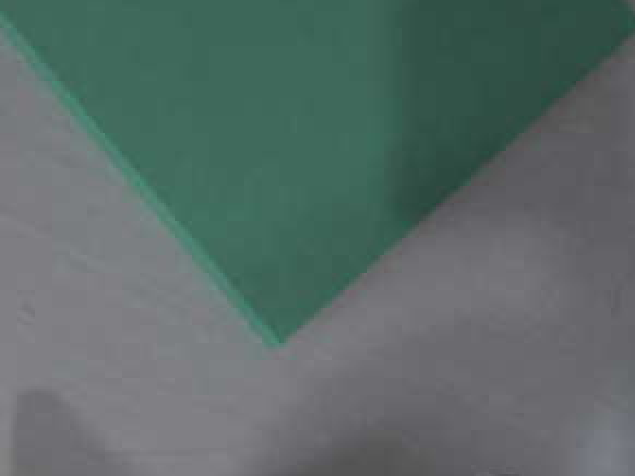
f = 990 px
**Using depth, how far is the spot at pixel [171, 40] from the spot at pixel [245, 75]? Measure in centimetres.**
The segment joining the spot at pixel [171, 40] and the spot at pixel [245, 75] has a length of 1.3 centimetres.

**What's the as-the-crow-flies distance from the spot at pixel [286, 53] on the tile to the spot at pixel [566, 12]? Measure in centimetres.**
The distance from the spot at pixel [286, 53] on the tile to the spot at pixel [566, 12] is 5.3 centimetres.

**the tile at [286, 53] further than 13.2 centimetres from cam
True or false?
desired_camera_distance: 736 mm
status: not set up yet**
True.

